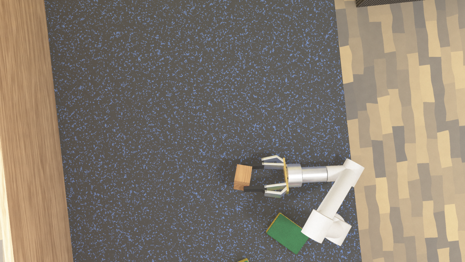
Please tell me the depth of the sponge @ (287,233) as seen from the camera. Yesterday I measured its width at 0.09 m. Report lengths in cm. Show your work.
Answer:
Actual size = 9.0 cm (your figure)
Opposite edges: (280, 243), (295, 223)
Apparent size = √((295 − 280)² + (243 − 223)²) = 25 px
Focal length ≈ 630 px
Distance from the camera = focal length × actual size ÷ apparent size = 630 × 9.0 ÷ 25 = 226.8 cm
